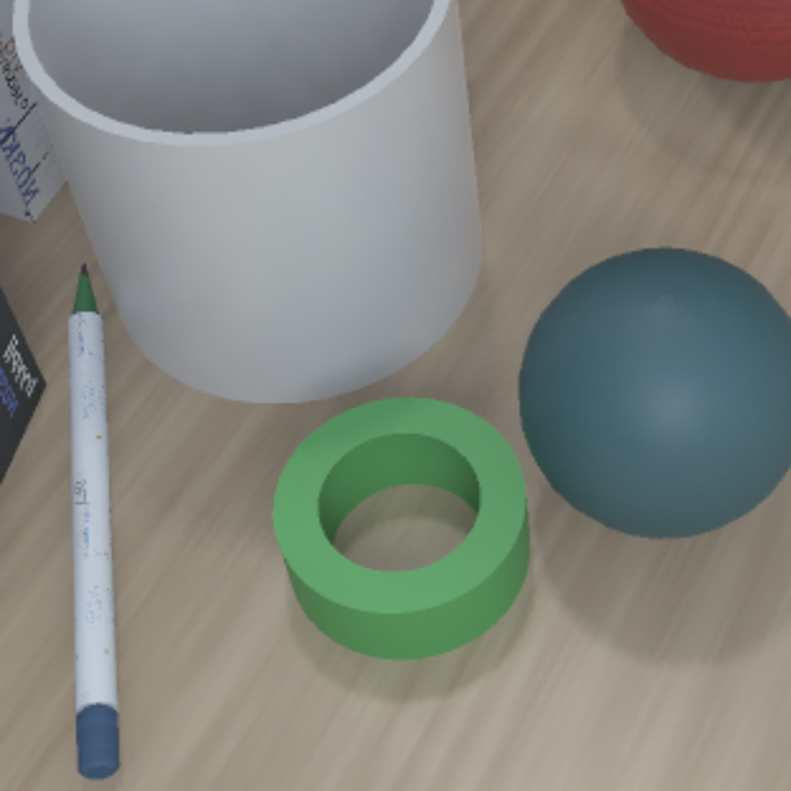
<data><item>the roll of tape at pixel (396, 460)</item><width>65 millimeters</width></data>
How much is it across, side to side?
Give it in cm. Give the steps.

Real span = 6.5 cm (as stated)
Answer: 6.5 cm
